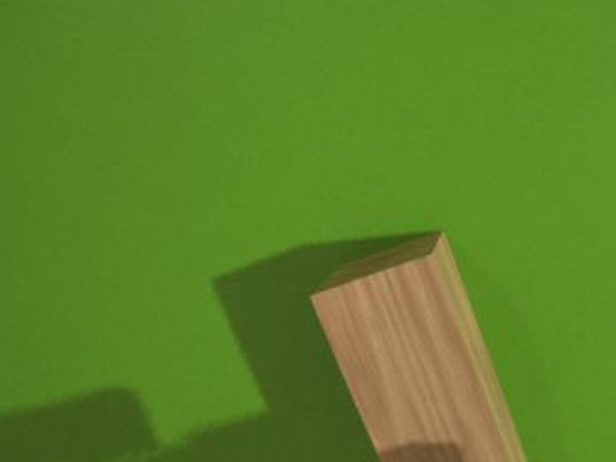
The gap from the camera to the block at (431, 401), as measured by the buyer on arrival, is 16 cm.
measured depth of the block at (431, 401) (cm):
16
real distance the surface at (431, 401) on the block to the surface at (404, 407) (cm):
0.8
